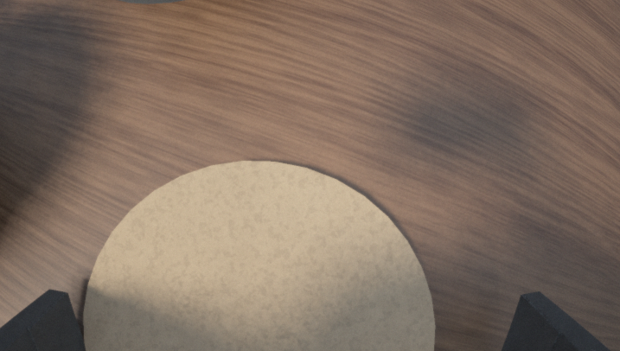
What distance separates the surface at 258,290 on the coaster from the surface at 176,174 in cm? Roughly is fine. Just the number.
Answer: 4
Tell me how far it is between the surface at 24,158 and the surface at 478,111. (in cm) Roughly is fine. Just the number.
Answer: 14
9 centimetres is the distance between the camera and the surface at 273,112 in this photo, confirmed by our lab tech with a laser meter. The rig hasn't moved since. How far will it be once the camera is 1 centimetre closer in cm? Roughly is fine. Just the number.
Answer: 8
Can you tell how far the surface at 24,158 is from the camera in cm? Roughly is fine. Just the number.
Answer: 8
